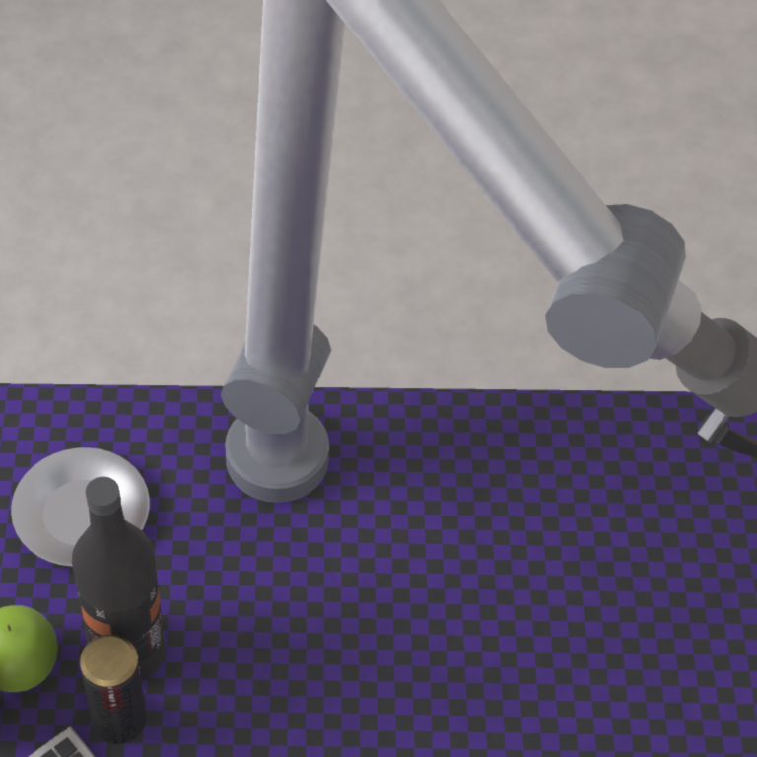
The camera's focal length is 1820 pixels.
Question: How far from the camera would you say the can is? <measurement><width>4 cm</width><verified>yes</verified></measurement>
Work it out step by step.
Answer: Physical size = 4.0 cm, as given
Opposite edges: (87, 694), (141, 683)
Apparent size = √((141 − 87)² + (694 − 683)²) = 55 px
Depth = focal length × physical size / apparent size = 1820 × 4.0 / 55 = 132.4 cm
